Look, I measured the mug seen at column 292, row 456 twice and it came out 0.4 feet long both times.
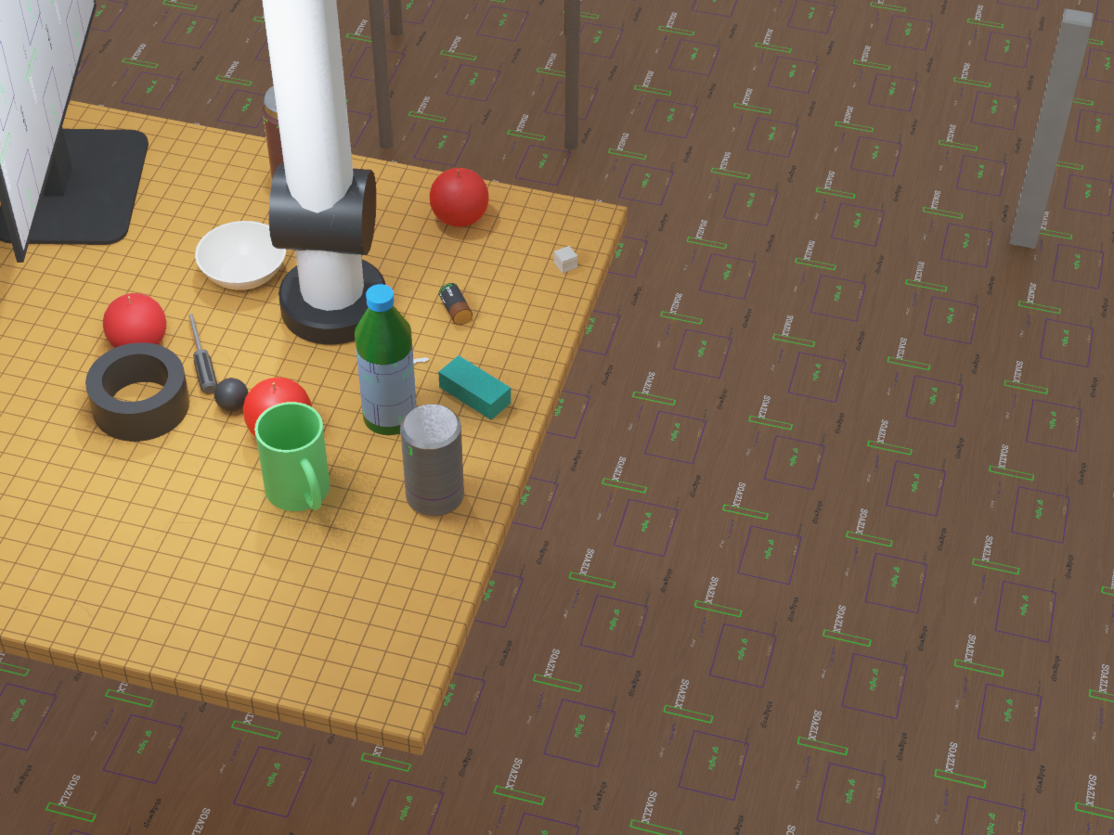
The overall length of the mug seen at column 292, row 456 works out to 0.4 feet.
